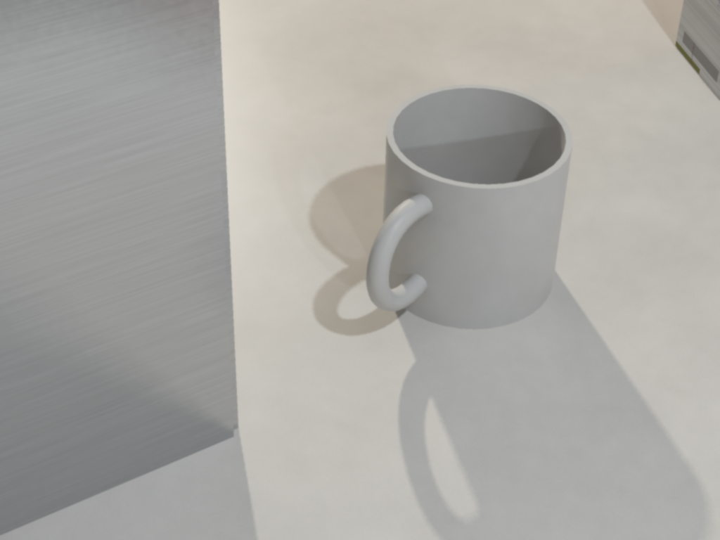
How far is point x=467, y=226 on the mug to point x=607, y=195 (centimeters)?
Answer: 14.7
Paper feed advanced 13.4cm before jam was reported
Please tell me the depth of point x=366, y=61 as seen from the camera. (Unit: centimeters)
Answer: 83.1
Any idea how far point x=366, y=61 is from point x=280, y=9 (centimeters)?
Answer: 8.1
